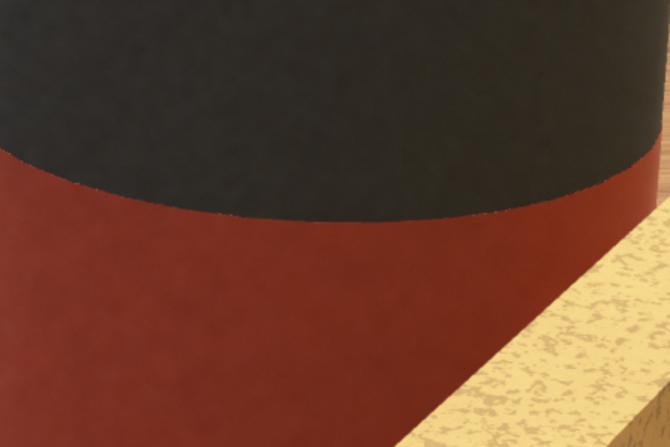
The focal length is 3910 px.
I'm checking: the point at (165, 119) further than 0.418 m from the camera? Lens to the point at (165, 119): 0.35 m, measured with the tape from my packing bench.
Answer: Nope.
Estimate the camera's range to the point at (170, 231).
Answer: 0.353 m from the camera.
